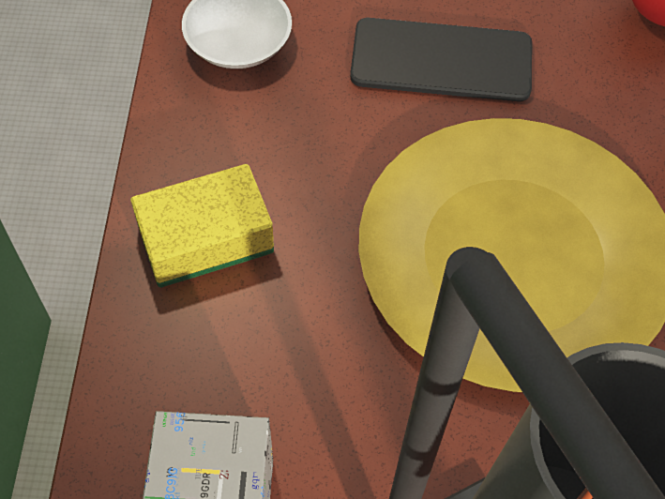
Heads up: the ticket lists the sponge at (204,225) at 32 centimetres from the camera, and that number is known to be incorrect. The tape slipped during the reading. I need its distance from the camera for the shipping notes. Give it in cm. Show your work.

True span ≈ 8.8 cm
Edges: (144, 242), (265, 205)
Span in pixels = √((265 - 144)² + (242 - 205)²) = 127 px
Focal length ≈ 990 px
Distance from the camera = focal length × true span / span in pixels = 990 × 8.8 / 127 = 68.6 cm
